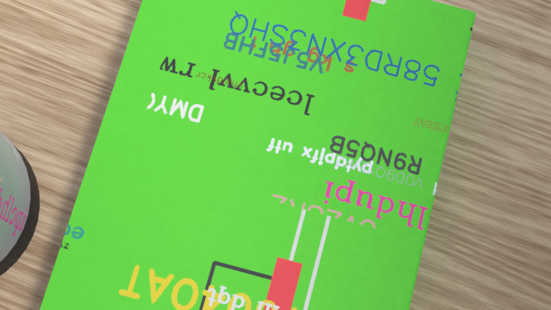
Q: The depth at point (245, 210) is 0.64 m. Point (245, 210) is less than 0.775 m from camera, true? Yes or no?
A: yes
